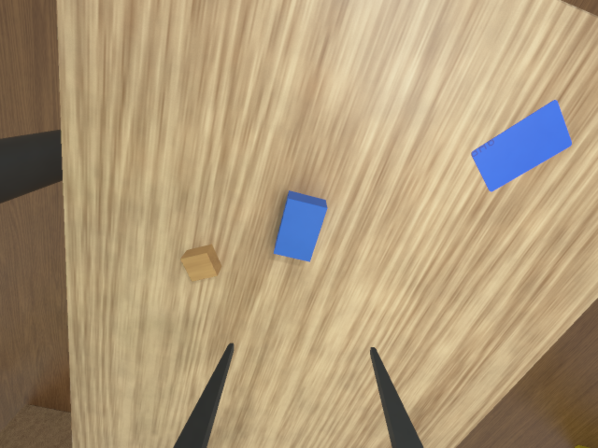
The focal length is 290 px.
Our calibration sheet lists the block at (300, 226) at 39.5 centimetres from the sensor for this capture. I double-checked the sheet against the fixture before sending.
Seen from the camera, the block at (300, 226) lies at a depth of 39.5 centimetres.
